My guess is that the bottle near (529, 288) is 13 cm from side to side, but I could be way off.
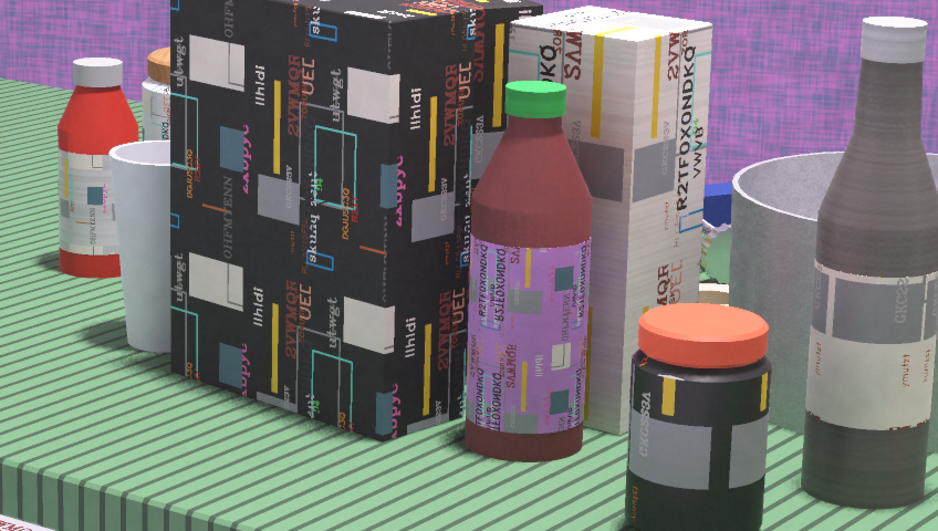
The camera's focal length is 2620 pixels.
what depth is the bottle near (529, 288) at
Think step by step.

Real size: about 5.9 cm
Opposite edges: (470, 269), (588, 273)
Apparent size = sqrt((588 - 470)^2 + (273 - 269)^2) = 118 px
Distance = focal length * real size / apparent size = 2620 * 5.9 / 118 = 131.0 cm
